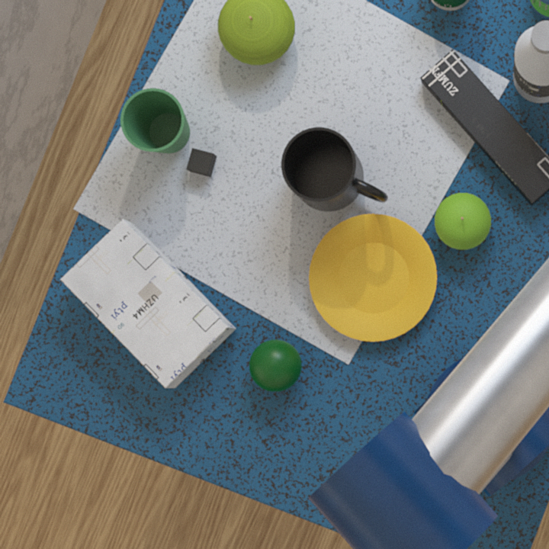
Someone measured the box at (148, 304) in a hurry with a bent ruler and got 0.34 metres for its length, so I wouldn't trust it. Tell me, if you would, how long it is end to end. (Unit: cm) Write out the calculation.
Depth ≈ 186.8 cm
Edge pixels: (93, 247), (202, 360)
Apparent size = sqrt((202 - 93)^2 + (360 - 247)^2) = 157 px
Focal length ≈ 1750 px
Real size = depth * apparent size / focal length = 186.8 * 157 / 1750 = 16.8 cm
